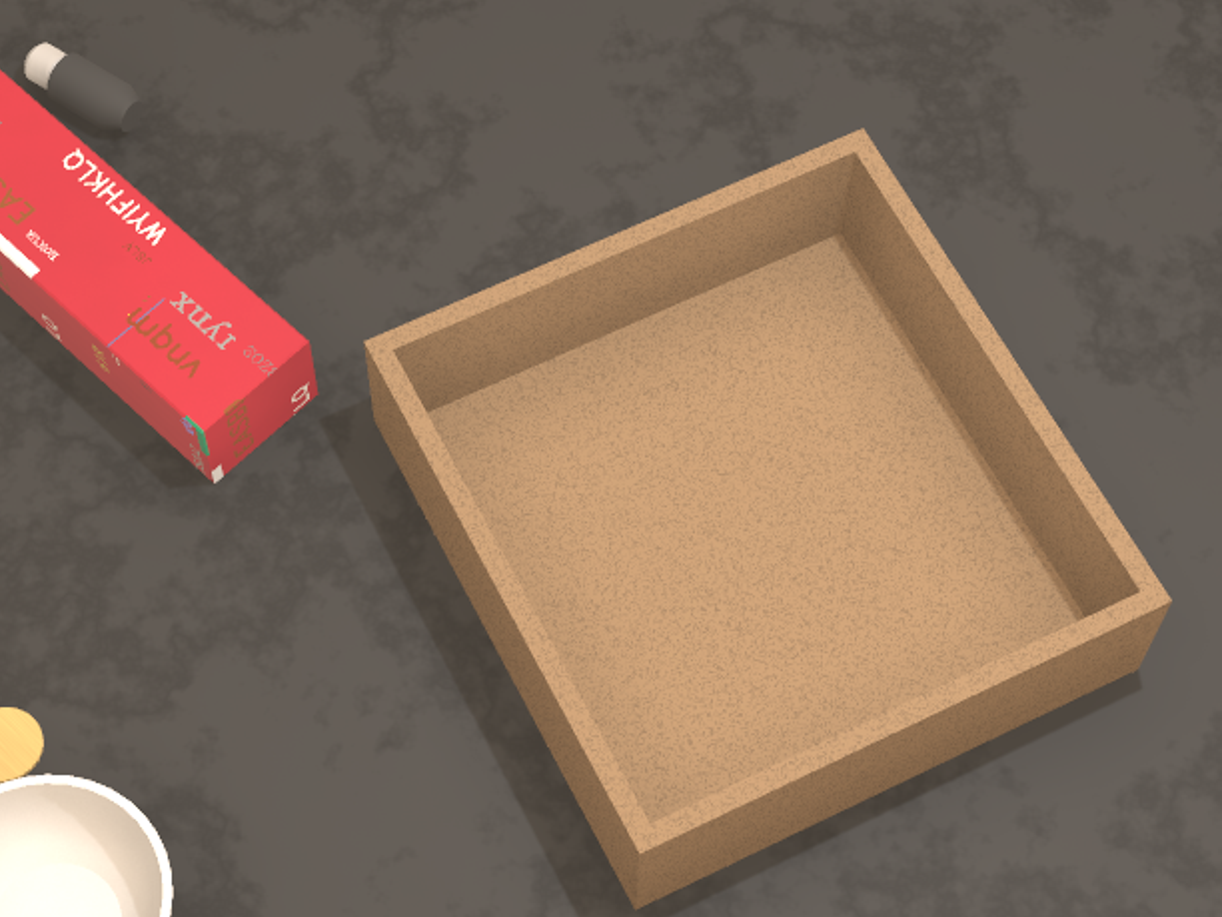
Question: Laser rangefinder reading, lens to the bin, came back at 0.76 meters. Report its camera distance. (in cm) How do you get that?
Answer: Depth: about 76.0 cm (given)
There's nothing to calculate: the depth is 76.0 cm.
